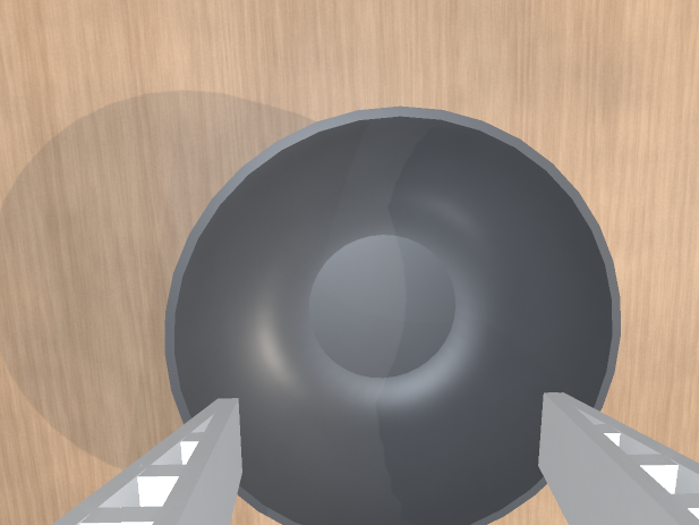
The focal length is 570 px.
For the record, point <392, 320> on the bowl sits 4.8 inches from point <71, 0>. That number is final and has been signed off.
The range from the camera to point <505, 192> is 5.8 inches.
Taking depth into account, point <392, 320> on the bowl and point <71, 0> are 4.8 inches apart.
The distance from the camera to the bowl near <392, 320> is 6.6 inches.
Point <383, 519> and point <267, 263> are 3 inches apart.
